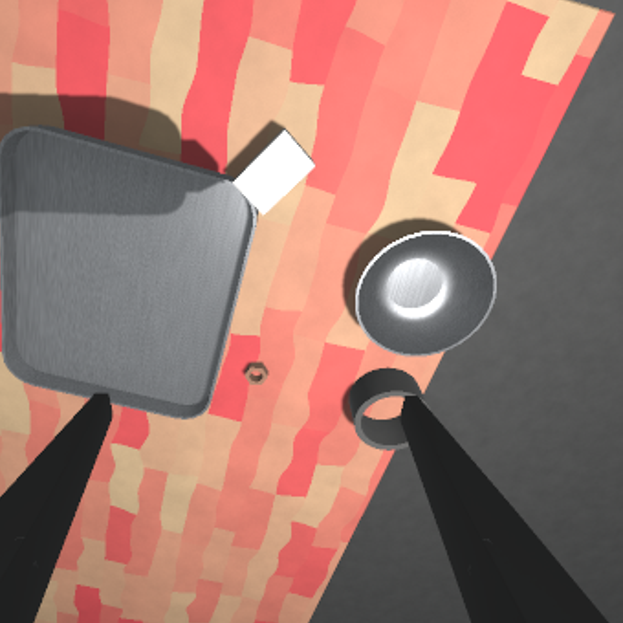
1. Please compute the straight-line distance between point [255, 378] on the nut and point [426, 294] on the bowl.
around 230 millimetres
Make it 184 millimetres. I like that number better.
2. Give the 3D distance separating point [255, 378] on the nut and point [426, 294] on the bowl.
around 230 millimetres
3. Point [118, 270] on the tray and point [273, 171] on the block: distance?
around 217 millimetres
